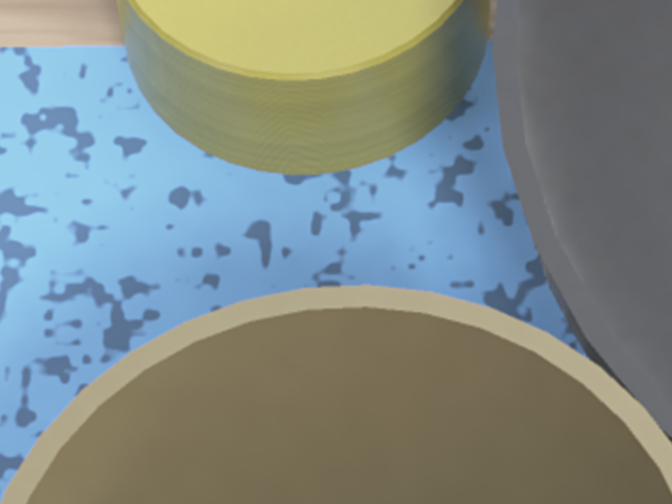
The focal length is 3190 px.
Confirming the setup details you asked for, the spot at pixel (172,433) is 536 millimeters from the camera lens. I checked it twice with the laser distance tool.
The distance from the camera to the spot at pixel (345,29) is 633 millimeters.
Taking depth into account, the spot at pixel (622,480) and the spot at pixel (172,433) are 76 millimeters apart.
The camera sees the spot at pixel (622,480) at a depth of 522 millimeters.
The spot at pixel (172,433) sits 536 millimeters from the camera.
